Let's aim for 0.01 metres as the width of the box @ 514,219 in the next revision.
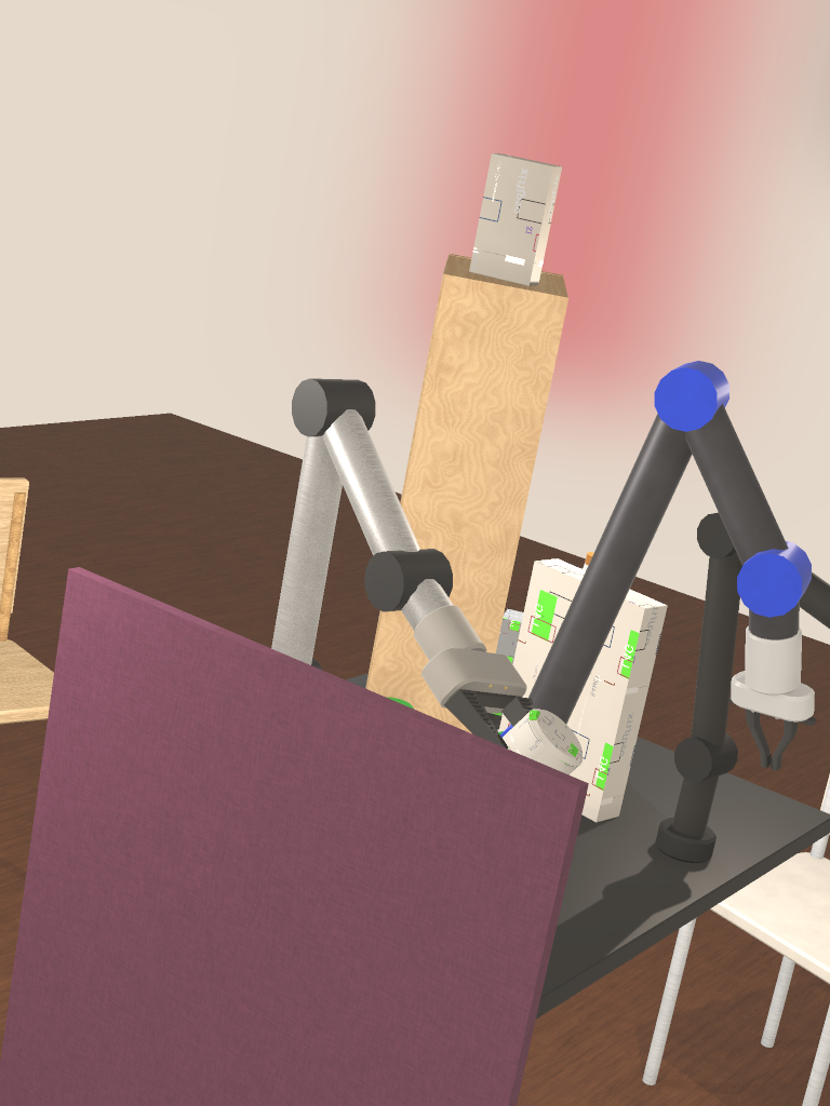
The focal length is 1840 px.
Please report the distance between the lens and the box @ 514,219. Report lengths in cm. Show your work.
Actual size: about 10.1 cm
Edge pixels: (480, 213), (549, 226)
Apparent size = sqrt((549 - 480)^2 + (226 - 213)^2) = 70 px
Distance from the camera = focal length * actual size / apparent size = 1840 * 10.1 / 70 = 265.5 cm
